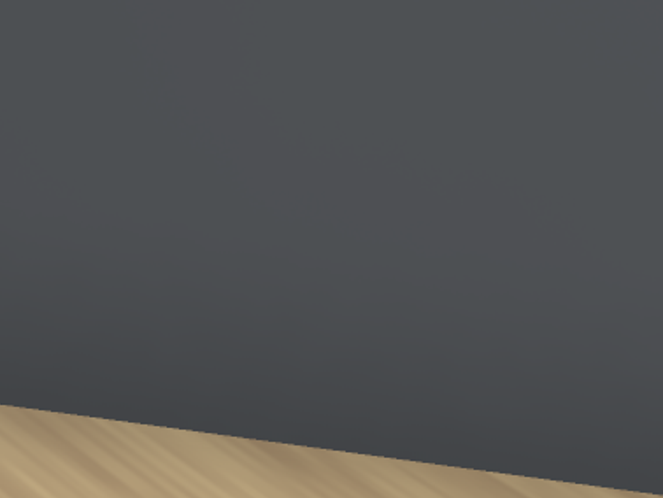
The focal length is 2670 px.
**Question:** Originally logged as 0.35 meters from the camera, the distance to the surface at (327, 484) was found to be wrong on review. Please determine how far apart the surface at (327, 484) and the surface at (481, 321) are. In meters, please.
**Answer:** 0.038 meters.

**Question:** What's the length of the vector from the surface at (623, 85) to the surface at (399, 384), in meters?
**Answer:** 0.067 meters.

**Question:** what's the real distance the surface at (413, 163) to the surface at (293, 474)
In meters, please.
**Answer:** 0.057 meters.

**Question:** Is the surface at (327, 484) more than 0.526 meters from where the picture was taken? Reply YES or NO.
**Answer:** NO.

